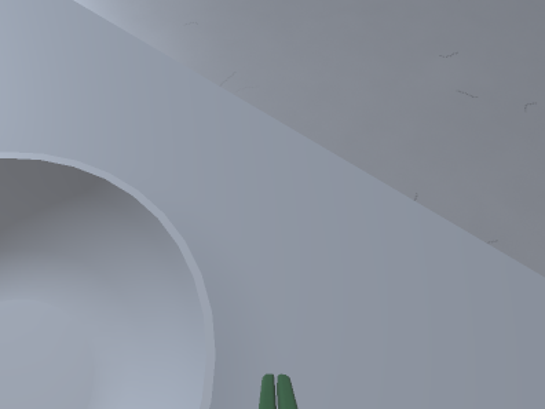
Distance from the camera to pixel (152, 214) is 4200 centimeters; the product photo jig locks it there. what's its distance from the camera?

Roughly 19.7 centimeters. The 4200 centimeters figure must have the wrong number or unit.

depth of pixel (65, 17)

around 30.5 centimeters

